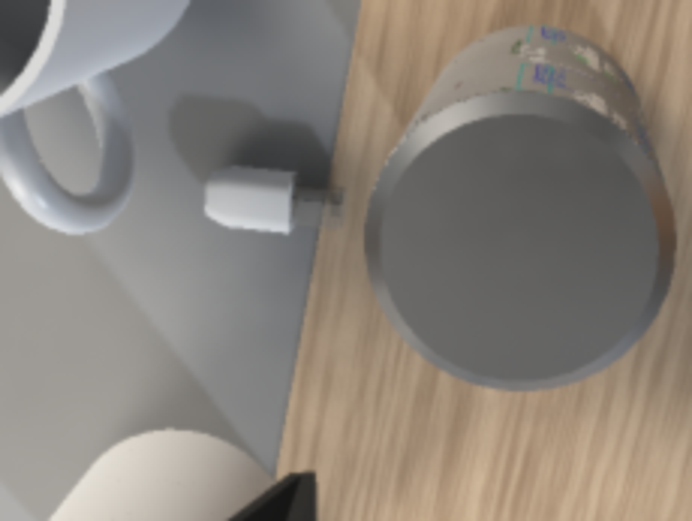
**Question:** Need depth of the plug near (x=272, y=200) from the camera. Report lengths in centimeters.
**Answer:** 38.9 centimetres

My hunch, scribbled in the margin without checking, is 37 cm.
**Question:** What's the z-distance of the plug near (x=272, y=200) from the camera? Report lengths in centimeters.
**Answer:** 38.9 centimetres

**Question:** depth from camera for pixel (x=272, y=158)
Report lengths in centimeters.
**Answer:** 40 centimetres

